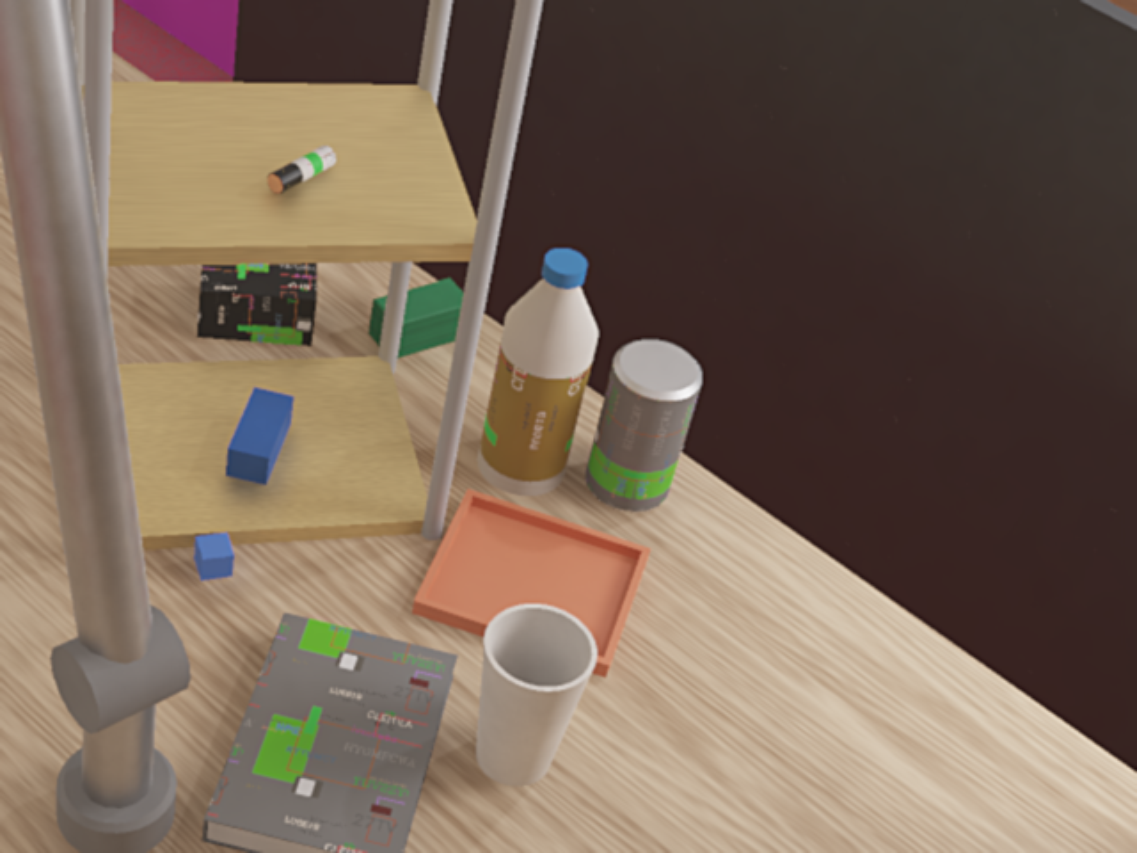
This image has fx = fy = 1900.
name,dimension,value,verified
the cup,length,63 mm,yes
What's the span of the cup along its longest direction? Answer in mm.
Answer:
63
